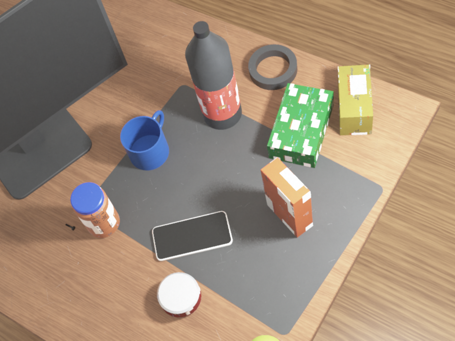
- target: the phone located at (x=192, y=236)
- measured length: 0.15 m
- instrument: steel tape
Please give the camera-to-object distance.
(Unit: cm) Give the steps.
Actual size ≈ 15.0 cm, as given
Opposite edges: (154, 244), (229, 227)
Size in the image = √((229 - 154)² + (244 - 227)²) = 77 px
Focal length ≈ 770 px
Distance from the camera = focal length · actual size / size in the image = 770 · 15.0 / 77 = 150.0 cm
